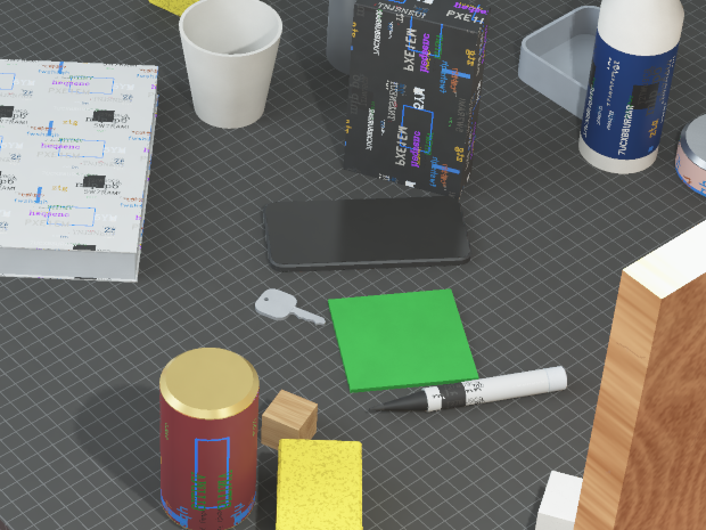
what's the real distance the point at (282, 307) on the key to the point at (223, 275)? 6 cm
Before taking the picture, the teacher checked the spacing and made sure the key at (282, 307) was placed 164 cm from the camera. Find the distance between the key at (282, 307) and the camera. 164 cm
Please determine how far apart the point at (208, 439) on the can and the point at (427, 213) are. 38 cm
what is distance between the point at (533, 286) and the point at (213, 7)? 37 cm
